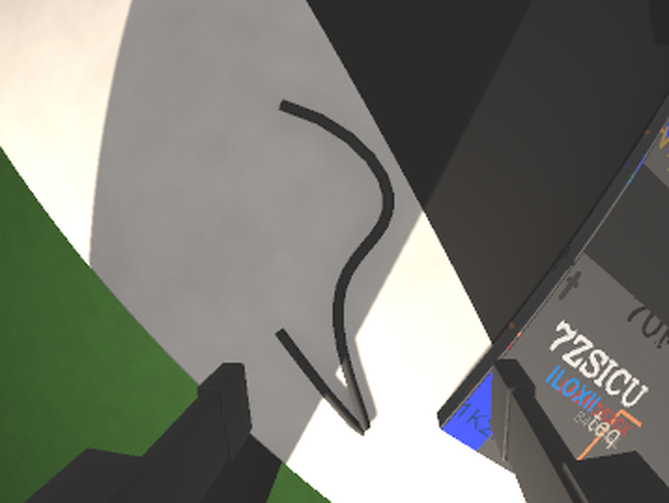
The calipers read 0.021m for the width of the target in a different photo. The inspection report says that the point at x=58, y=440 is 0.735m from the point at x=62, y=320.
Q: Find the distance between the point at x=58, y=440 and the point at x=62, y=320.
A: 0.735m
